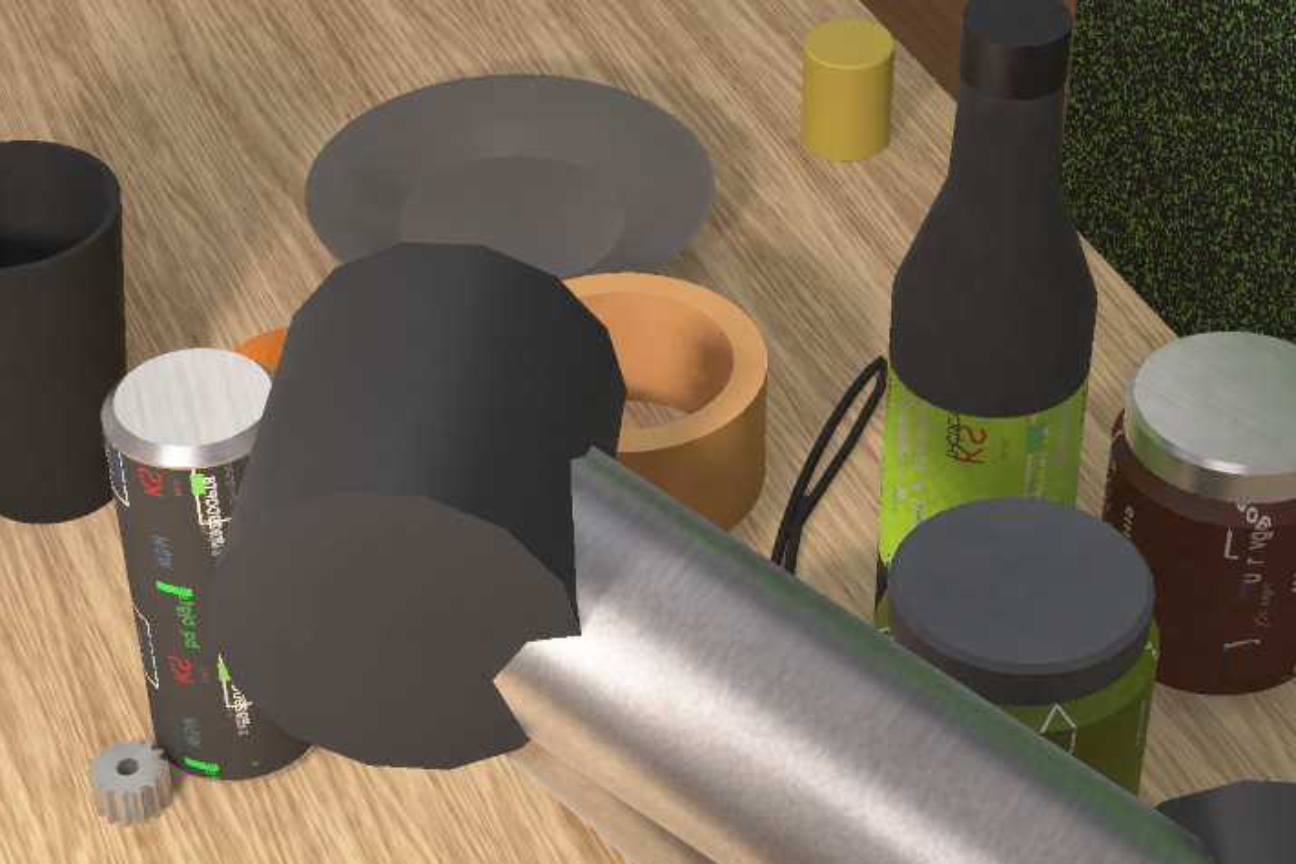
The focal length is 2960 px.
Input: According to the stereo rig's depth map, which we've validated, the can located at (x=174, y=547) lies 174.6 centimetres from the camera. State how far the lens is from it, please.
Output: 174.6 centimetres
